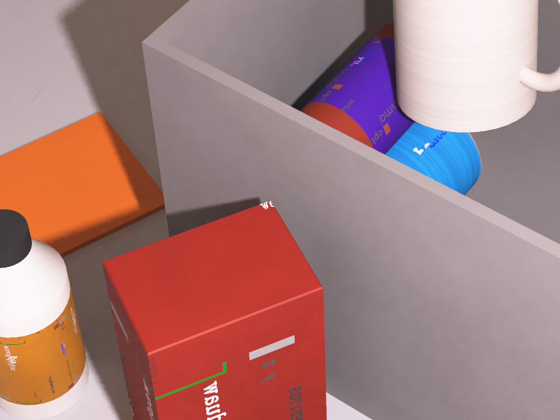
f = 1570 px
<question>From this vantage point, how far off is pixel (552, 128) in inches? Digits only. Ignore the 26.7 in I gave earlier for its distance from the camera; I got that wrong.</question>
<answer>41.2</answer>
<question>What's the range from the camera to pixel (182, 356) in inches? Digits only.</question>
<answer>29.2</answer>
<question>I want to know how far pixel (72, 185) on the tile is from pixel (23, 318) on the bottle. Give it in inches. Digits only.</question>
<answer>7.8</answer>
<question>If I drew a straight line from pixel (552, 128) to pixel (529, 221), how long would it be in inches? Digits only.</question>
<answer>3.3</answer>
